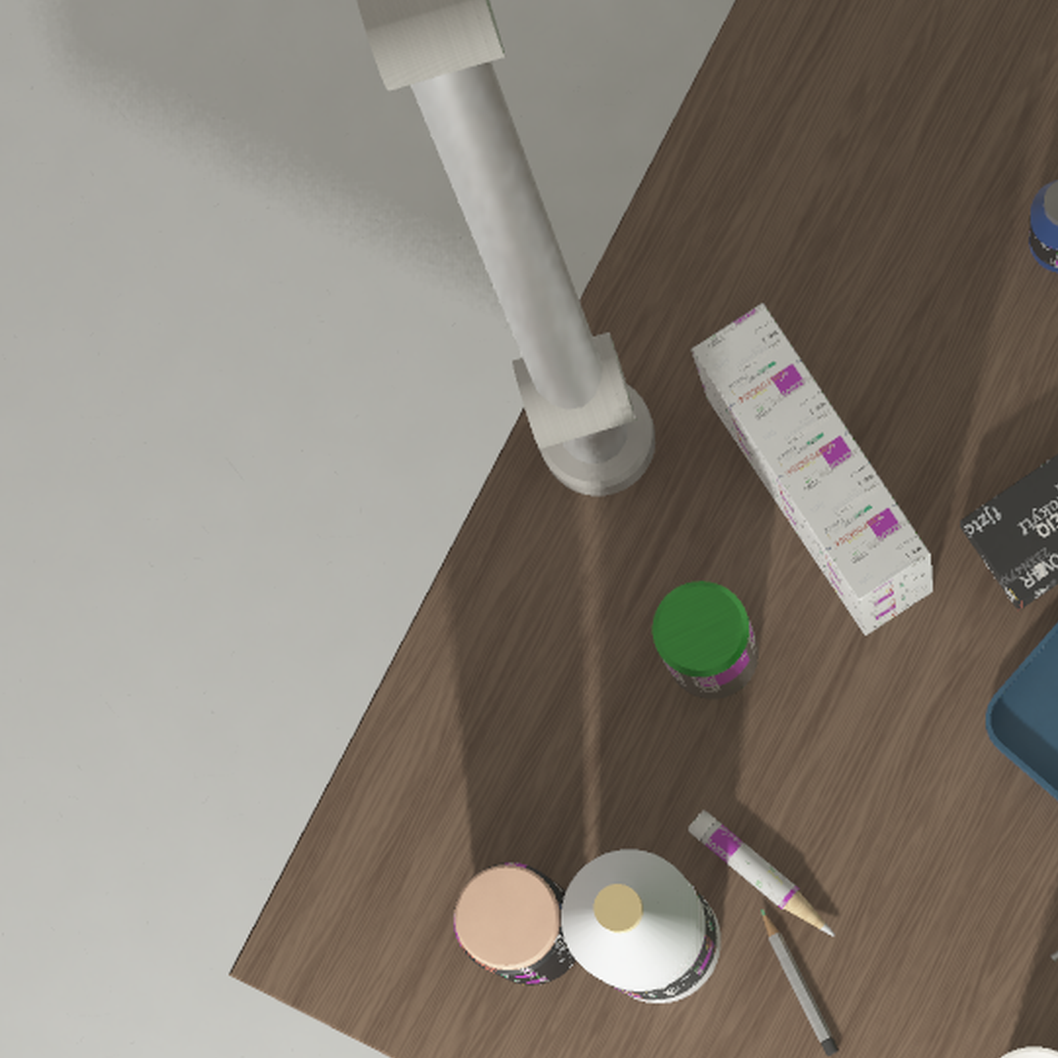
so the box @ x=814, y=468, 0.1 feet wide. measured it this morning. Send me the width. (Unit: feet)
0.1 feet.
